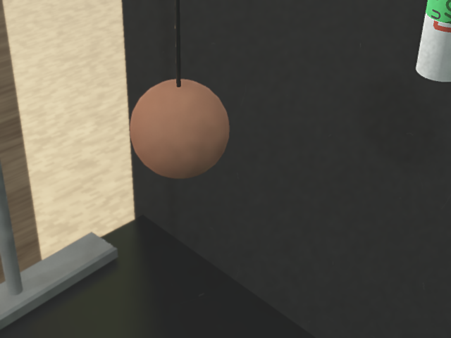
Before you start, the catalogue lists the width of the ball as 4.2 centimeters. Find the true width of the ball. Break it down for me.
Physical size ~ 4.2 cm (as stated)
Answer: 4.2 cm
